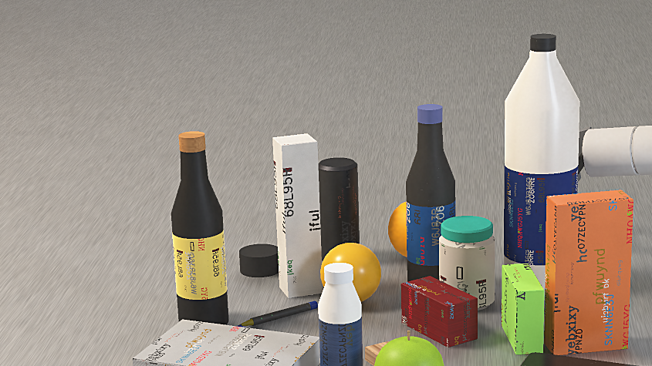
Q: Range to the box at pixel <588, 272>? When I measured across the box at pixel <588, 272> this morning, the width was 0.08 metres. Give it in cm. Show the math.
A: Real size = 8.0 cm, as given
Opposite edges: (545, 272), (630, 273)
Size in pixels = √((630 - 545)² + (273 - 272)²) = 85 px
Focal length ≈ 1470 px
Distance from the camera = focal length · real size / size in pixels = 1470 · 8.0 / 85 = 138.4 cm
